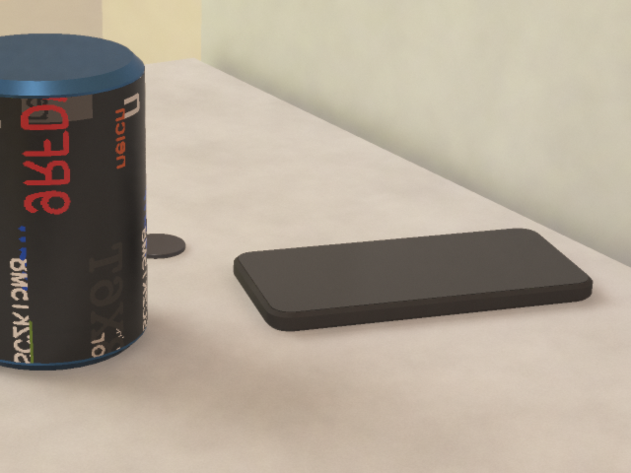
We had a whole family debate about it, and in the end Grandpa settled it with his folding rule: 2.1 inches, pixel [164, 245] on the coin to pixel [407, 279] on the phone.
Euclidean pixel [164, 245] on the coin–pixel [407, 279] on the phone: 2.1 inches
